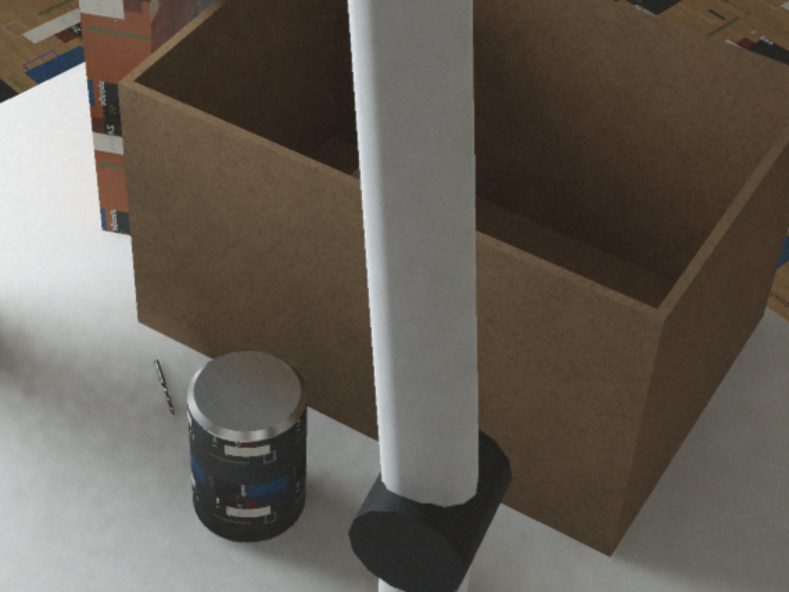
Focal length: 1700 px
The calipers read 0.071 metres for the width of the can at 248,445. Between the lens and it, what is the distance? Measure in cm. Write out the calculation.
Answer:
Actual size = 7.1 cm (given)
Edges: (190, 447), (305, 447)
Size in pixels = 305 - 190 = 115 px
Depth = focal length * actual size / size in pixels = 1700 * 7.1 / 115 = 105.0 cm
